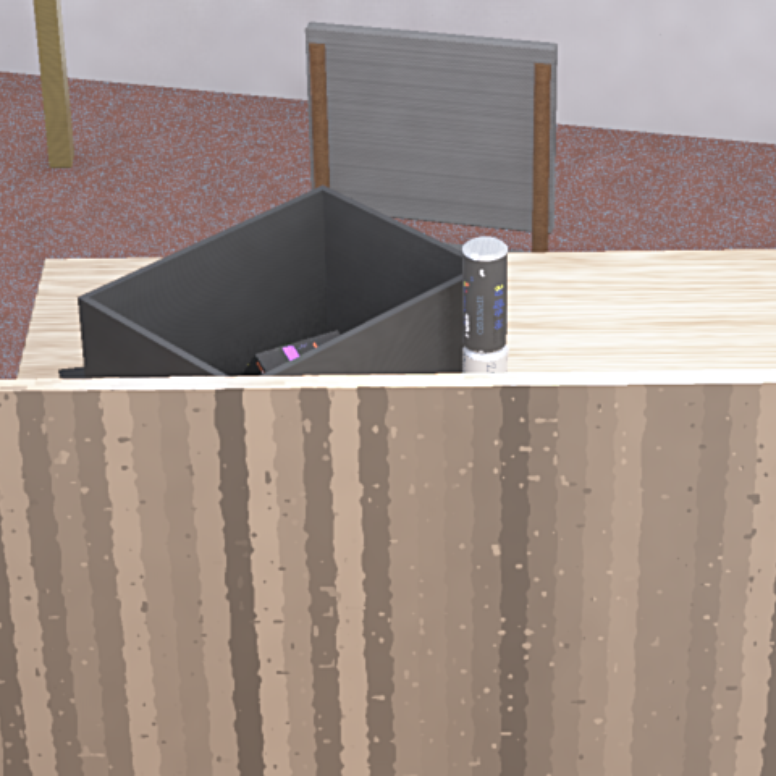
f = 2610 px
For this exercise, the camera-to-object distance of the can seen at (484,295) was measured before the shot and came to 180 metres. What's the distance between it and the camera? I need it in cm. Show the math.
180 metres can't be right, so I'll go by the picture.
Physical size: about 14.0 cm
Endpoints: (485, 236), (485, 353)
Size in pixels = 353 - 236 = 117 px
Distance = focal length * physical size / size in pixels = 2610 * 14.0 / 117 = 312.3 cm
